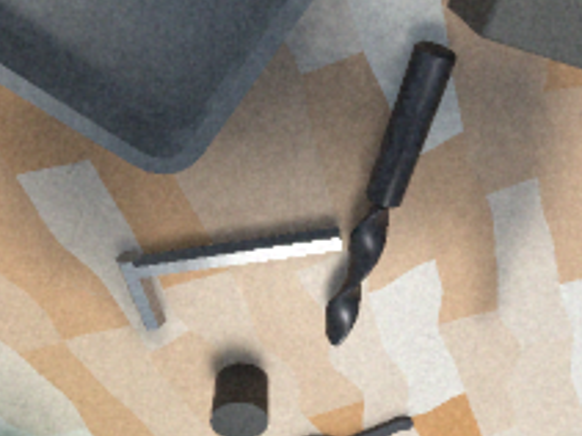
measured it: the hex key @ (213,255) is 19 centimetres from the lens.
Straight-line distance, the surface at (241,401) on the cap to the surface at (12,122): 11.5 centimetres.
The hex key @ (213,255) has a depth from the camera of 19 centimetres.
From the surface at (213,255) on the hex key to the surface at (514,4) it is 11.2 centimetres.
